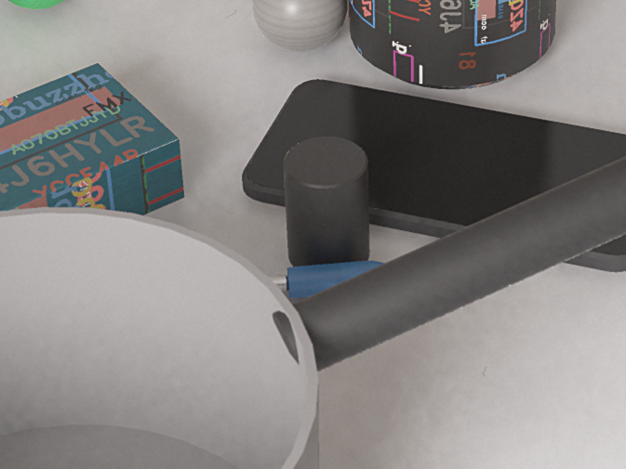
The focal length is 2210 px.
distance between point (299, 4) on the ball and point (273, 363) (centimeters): 25.6
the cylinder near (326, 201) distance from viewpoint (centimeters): 78.9
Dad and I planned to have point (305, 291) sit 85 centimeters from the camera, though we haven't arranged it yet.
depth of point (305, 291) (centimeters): 80
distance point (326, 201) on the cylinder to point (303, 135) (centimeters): 8.5
